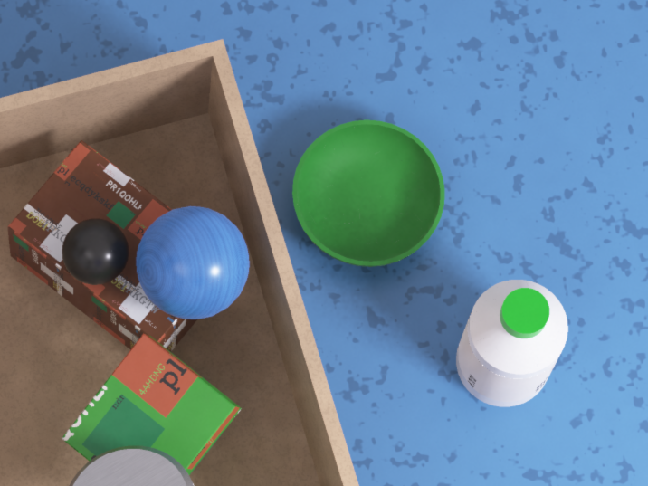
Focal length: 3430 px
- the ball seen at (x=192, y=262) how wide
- 0.07 meters
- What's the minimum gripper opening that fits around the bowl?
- 0.1 meters
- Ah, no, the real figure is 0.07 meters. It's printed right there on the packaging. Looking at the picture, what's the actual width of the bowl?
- 0.07 meters
